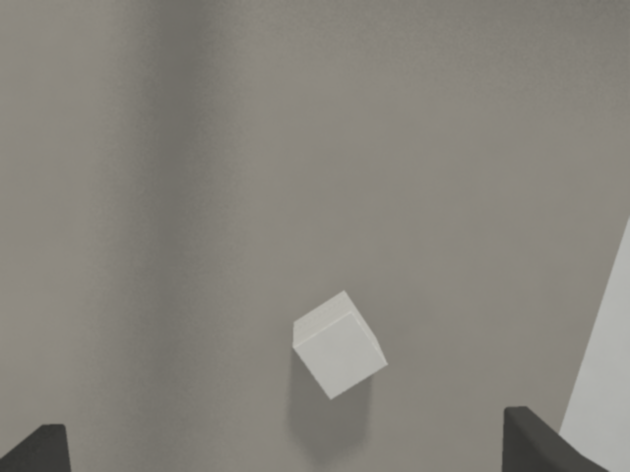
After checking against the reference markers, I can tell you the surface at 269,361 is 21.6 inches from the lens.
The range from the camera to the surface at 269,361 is 21.6 inches.
